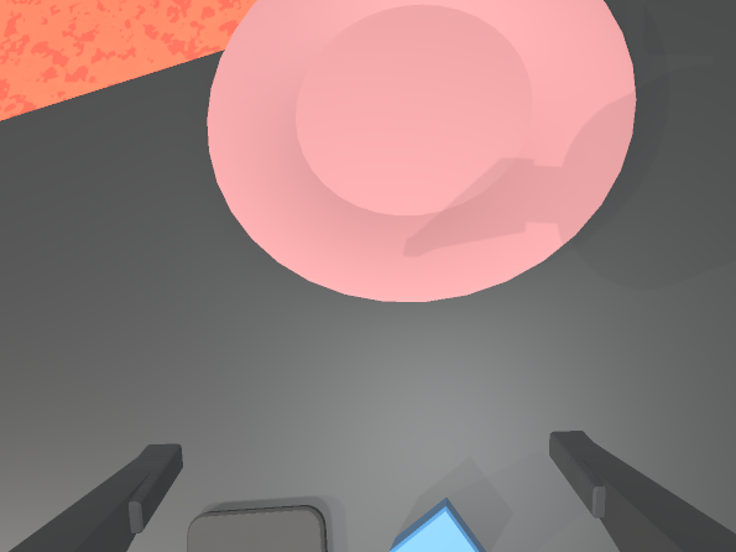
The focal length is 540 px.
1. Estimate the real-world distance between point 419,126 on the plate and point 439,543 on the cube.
0.217 meters
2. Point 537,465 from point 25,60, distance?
0.418 meters
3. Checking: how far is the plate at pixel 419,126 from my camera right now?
0.314 meters
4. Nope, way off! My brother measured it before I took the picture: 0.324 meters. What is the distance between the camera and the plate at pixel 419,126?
0.324 meters
